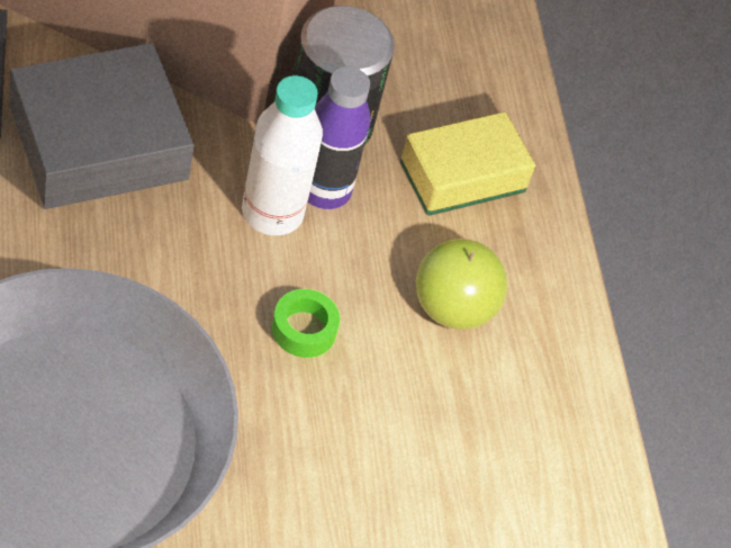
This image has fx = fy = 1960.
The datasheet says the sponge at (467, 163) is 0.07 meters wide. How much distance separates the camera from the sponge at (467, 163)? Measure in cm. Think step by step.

Real size ≈ 7.0 cm (from the question)
Opposite edges: (457, 123), (477, 204)
Size in pixels = √((477 - 457)² + (204 - 123)²) = 83 px
Distance = focal length · real size / size in pixels = 1960 · 7.0 / 83 = 165.3 cm
